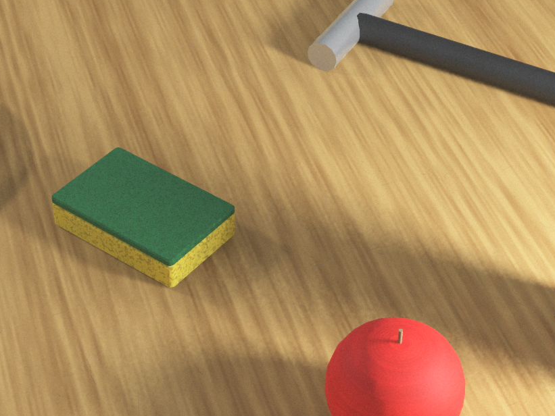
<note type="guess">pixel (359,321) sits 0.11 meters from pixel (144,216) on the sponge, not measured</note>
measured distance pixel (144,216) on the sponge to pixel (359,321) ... 0.168 meters.
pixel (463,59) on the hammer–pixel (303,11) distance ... 0.164 meters.
